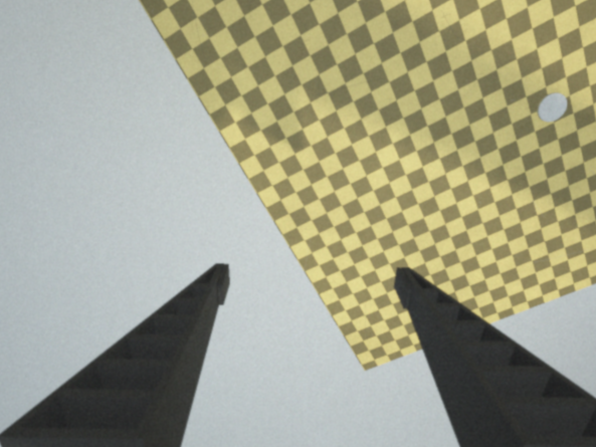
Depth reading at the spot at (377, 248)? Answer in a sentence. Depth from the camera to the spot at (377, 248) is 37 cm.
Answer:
Seen from the camera, the spot at (377, 248) lies at a depth of 37 cm.
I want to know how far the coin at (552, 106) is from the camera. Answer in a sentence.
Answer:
The camera sees the coin at (552, 106) at a depth of 31 cm.
